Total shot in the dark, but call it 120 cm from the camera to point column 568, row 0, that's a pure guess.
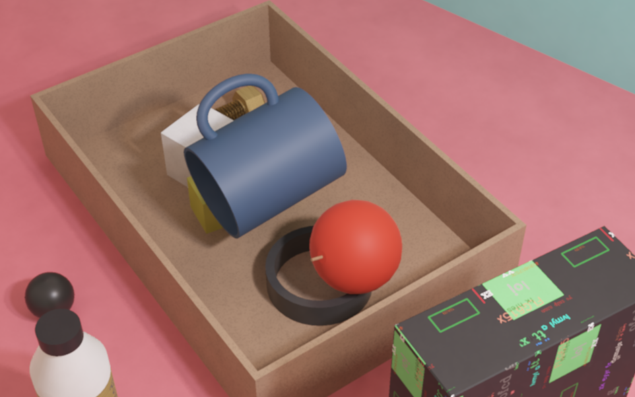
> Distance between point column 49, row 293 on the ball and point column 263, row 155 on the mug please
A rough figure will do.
21 cm
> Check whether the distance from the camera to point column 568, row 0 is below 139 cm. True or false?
true
